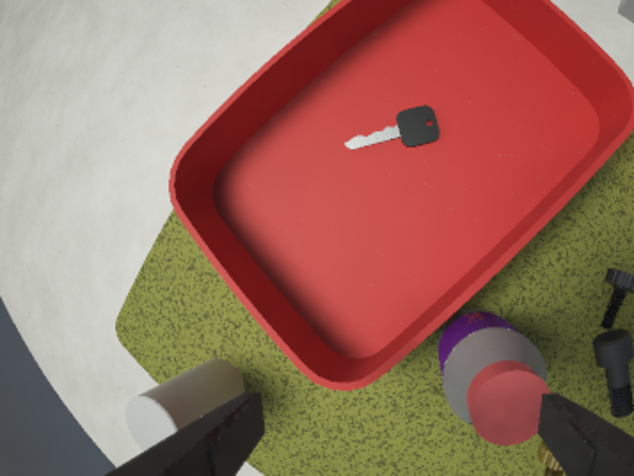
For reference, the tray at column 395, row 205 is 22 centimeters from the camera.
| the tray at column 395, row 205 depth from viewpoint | 22 centimeters. |
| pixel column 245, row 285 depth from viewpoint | 20.6 centimeters. |
